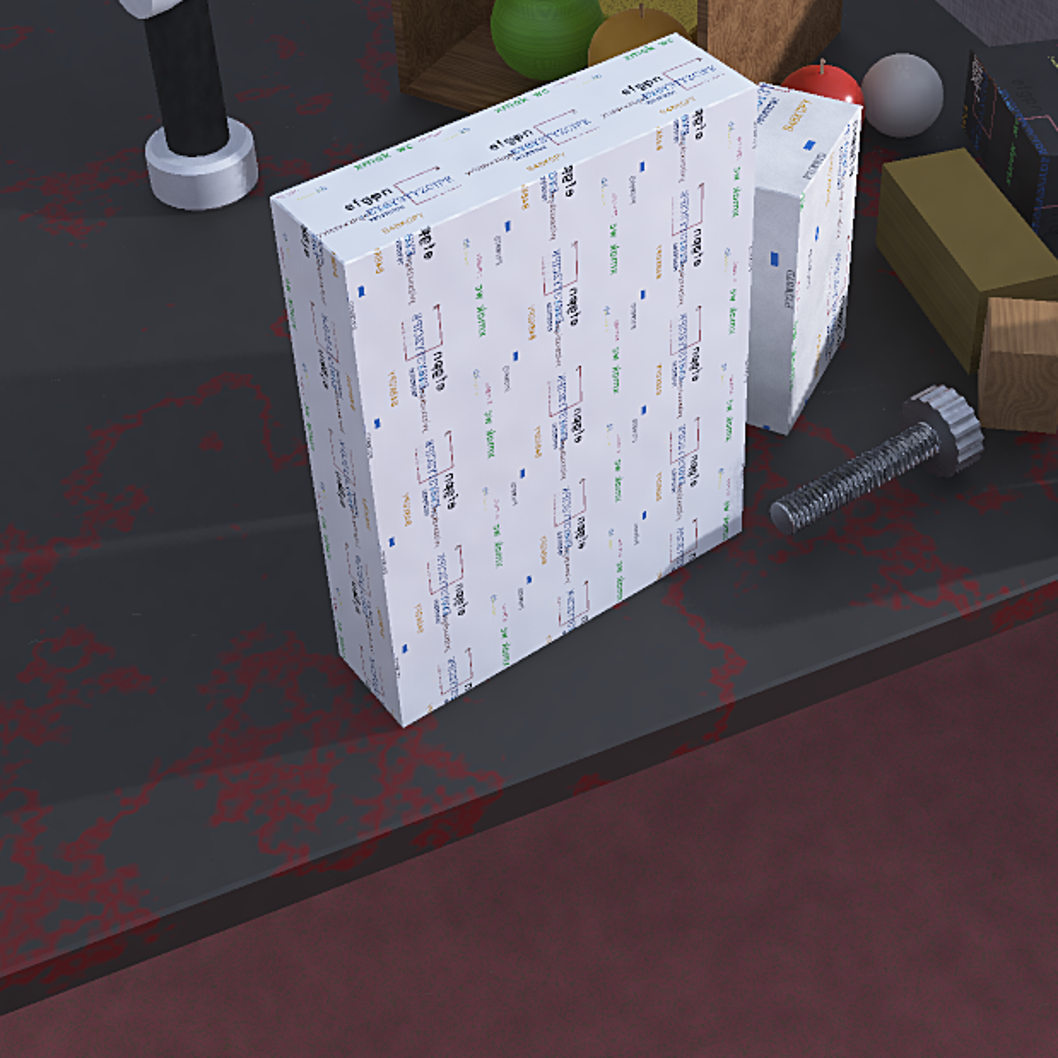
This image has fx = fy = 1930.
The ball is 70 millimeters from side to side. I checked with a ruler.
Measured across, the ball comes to 70 millimeters.
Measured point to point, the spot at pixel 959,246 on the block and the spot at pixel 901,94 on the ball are 259 millimeters apart.
